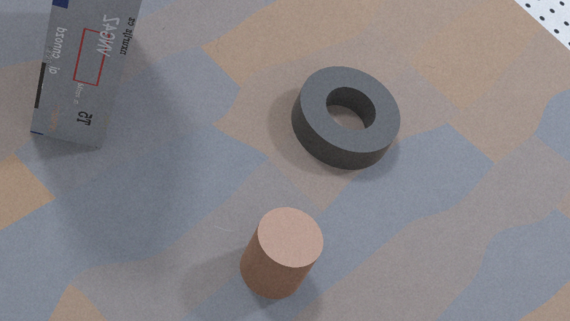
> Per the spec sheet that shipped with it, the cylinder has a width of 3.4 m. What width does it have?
3.4 m can't be right. It looks like about 3.4 cm.
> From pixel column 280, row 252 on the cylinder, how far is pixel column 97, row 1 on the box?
Around 15.5 cm
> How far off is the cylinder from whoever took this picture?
Around 53 cm
